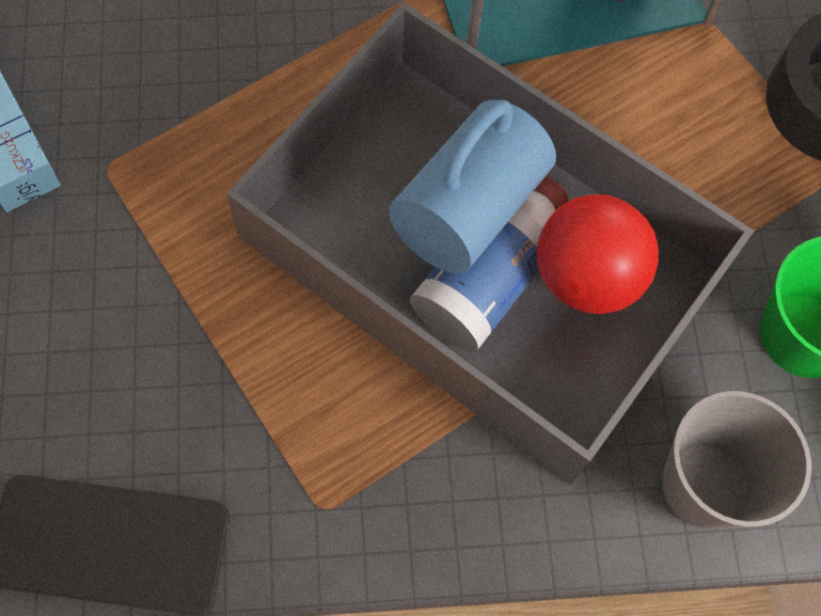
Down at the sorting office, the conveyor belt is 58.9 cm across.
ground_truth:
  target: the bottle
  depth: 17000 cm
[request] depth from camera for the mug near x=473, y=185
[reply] about 74.2 cm
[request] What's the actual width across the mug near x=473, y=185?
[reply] about 6.4 cm
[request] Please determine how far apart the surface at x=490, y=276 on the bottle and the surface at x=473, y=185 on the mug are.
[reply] about 7.4 cm
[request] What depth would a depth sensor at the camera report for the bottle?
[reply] It looks closer to 78.2 cm, so I'd double-check that 17000 cm.
